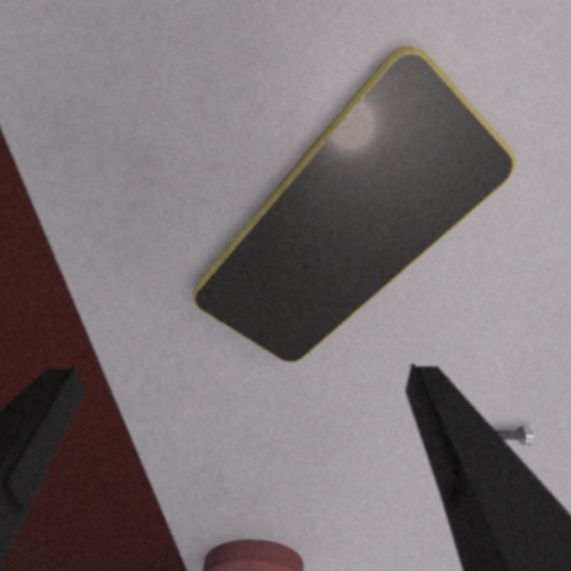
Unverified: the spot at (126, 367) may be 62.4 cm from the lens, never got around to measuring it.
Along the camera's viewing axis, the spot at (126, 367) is 24.7 cm out.
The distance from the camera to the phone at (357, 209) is 18.3 cm.
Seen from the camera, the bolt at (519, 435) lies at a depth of 26.3 cm.
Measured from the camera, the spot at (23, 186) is 89.3 cm away.
